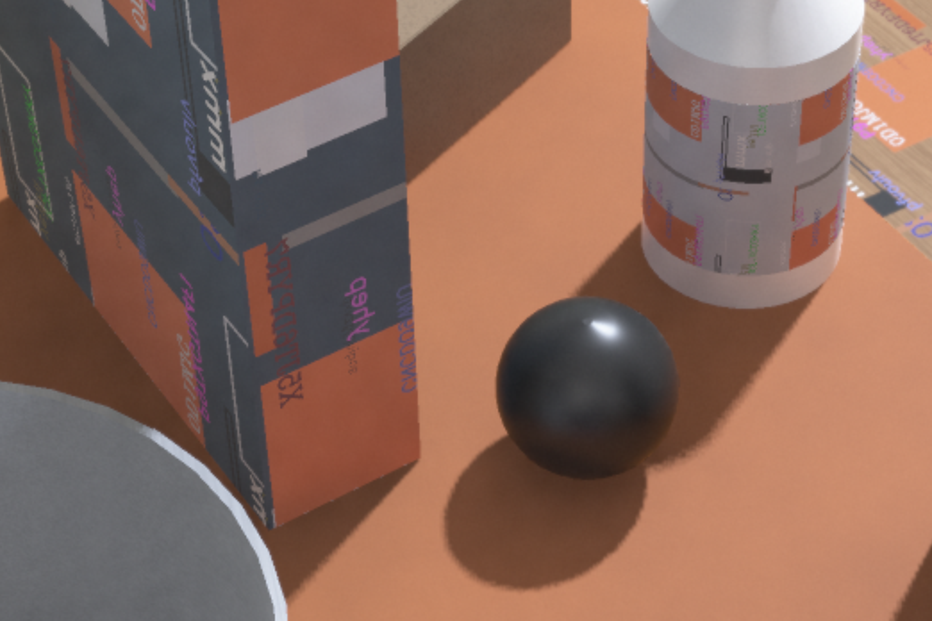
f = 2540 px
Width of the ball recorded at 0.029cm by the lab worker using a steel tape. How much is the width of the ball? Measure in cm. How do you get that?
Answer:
0.029cm can't be right, so I'll go by the picture.
Depth ≈ 77.1 cm
Edges: (495, 388), (677, 388)
Size in the image = 677 − 495 = 182 px
True size = depth × size in the image ÷ focal length = 77.1 × 182 ÷ 2540 = 5.5 cm
